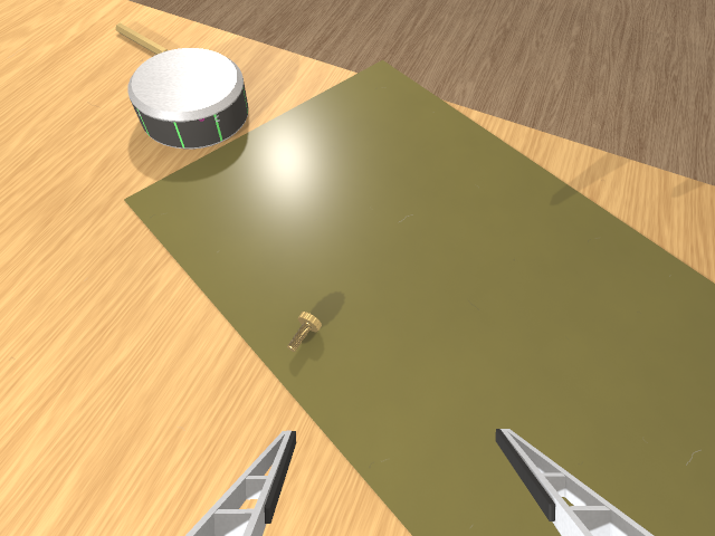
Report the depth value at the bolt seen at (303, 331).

Around 262 mm

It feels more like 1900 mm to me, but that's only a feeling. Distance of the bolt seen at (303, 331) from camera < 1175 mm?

Yes

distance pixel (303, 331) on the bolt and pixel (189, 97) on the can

Around 196 mm

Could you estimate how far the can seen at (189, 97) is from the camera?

Around 327 mm

